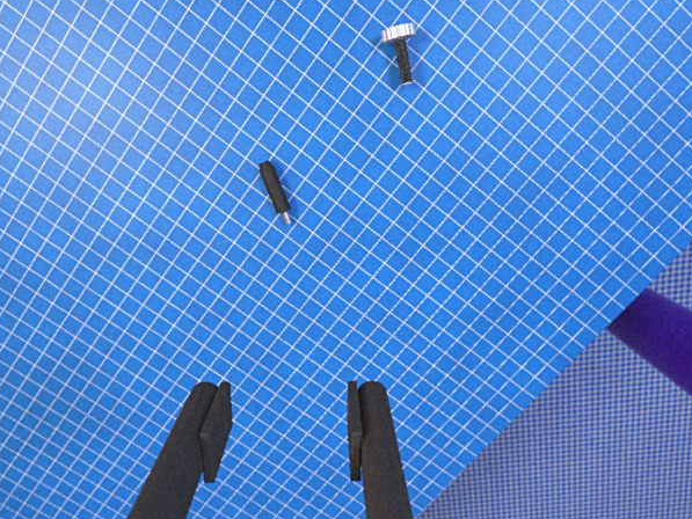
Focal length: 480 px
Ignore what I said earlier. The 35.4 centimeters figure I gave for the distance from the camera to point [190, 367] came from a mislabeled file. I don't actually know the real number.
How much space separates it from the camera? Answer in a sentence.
Relative to the camera, point [190, 367] sits at a depth of 42.8 centimeters.

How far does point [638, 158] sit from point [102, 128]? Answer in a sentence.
A straight line from point [102, 128] to point [638, 158] would be 41.9 centimeters long.

